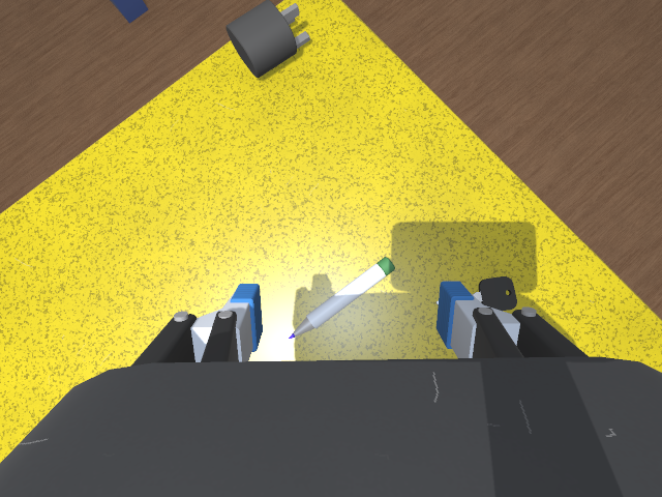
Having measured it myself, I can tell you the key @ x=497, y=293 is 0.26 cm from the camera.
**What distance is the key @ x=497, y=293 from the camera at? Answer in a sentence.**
0.26 cm can't be right. It looks like about 0.26 meters.

